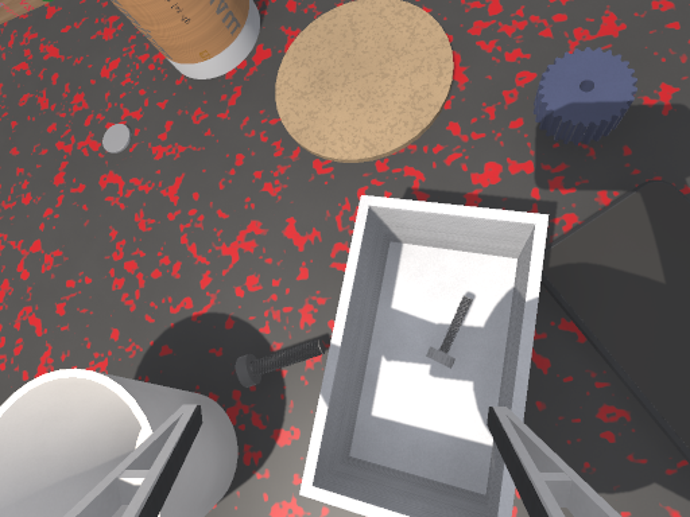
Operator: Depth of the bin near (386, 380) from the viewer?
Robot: 20.4cm
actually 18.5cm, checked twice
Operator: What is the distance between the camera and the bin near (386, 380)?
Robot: 18.5cm
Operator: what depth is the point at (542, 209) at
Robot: 18.8cm
